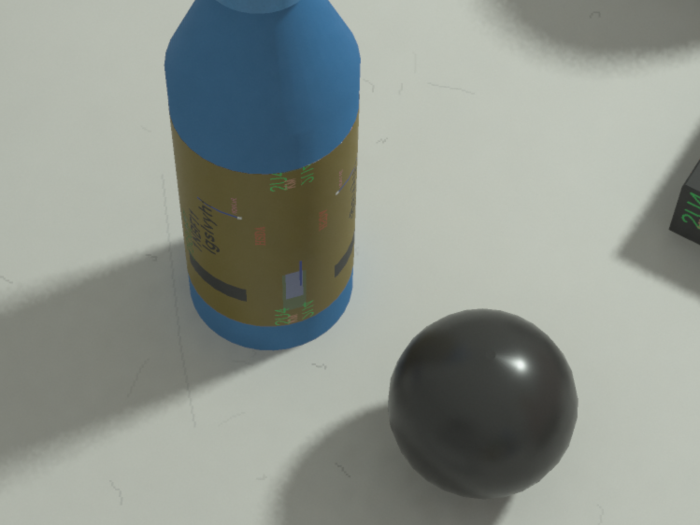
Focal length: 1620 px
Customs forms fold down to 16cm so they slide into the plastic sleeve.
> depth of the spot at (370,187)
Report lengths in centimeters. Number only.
56.7
